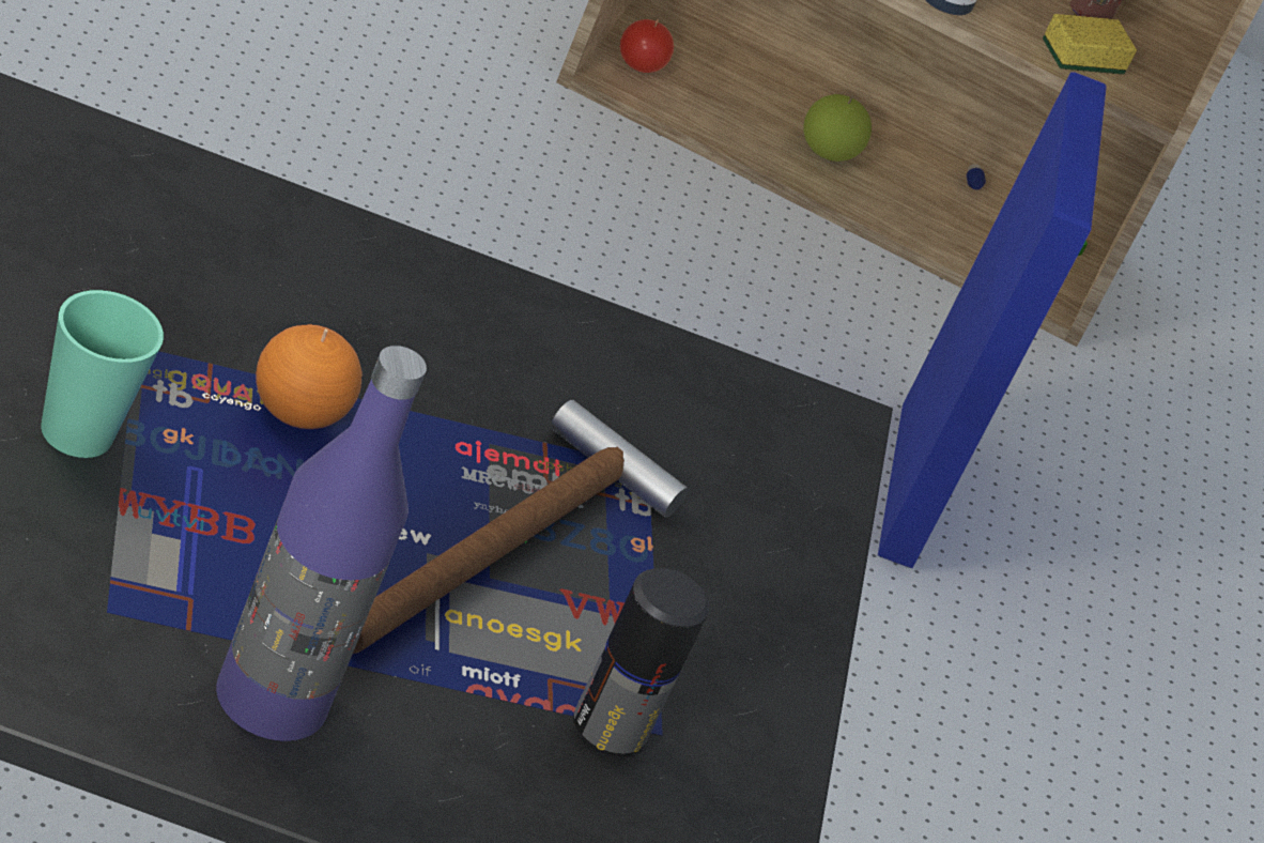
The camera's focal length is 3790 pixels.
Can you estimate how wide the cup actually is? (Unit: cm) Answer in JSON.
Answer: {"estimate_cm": 6}
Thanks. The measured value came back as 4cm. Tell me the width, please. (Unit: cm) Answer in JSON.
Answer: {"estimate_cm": 4}
